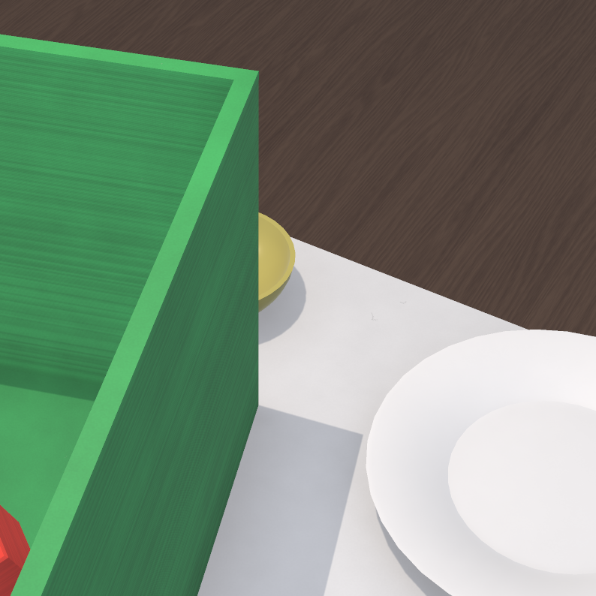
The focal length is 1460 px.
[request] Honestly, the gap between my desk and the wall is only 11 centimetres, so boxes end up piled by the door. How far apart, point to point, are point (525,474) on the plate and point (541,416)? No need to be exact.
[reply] about 4 centimetres
